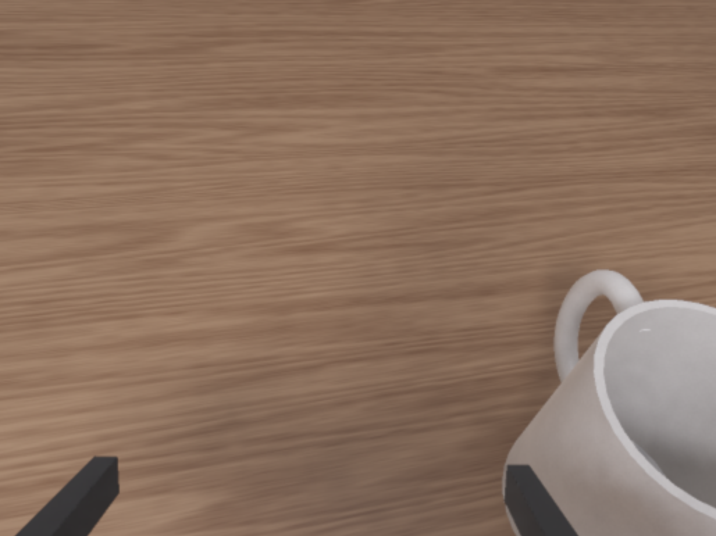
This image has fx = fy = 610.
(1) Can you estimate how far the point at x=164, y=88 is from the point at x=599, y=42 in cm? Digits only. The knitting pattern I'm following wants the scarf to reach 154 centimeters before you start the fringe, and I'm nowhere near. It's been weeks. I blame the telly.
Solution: 35.2
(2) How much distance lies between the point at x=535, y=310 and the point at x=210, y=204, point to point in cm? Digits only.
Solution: 18.3
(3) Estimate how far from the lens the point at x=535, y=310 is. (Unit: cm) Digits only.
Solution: 31.4
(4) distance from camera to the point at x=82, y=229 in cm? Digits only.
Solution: 31.1
